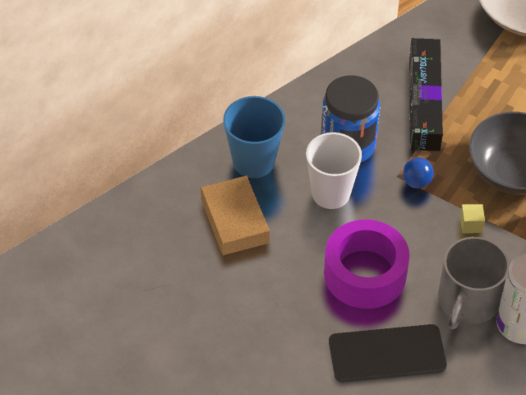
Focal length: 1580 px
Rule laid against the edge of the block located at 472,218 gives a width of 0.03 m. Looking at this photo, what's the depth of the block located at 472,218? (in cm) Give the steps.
Physical size = 3.0 cm (from the question)
Opposite edges: (460, 219), (484, 218)
Apparent size = √((484 - 460)² + (219 - 218)²) = 24 px
Depth = focal length · physical size / apparent size = 1580 · 3.0 / 24 = 197.5 cm
